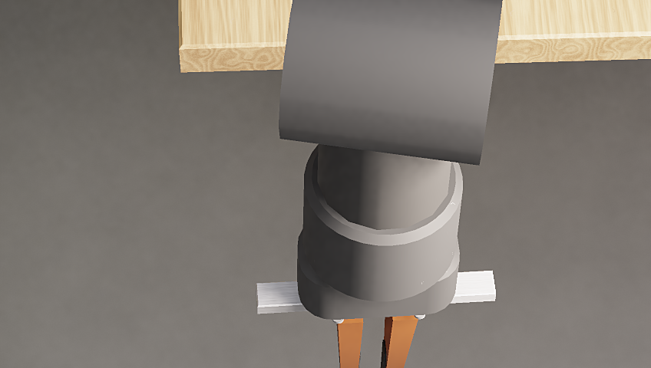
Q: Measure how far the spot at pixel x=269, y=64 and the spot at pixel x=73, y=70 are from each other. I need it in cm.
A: 72 cm
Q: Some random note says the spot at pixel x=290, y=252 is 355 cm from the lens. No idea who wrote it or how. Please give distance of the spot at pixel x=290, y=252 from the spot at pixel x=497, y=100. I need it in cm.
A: 24.4 cm
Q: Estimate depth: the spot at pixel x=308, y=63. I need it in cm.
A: 75.4 cm
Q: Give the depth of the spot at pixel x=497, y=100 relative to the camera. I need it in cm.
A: 196.2 cm
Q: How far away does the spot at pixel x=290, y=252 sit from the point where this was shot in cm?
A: 188.6 cm
